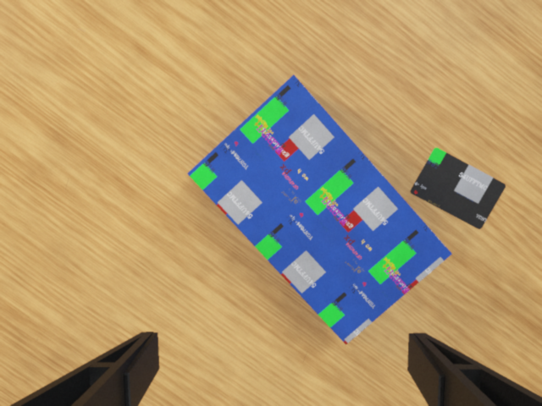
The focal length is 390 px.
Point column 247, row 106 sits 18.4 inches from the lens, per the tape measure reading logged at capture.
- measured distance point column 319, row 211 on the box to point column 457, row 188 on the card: 7.2 inches.
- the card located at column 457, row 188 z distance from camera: 18.7 inches.
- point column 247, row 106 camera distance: 18.4 inches.
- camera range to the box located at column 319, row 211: 16.7 inches.
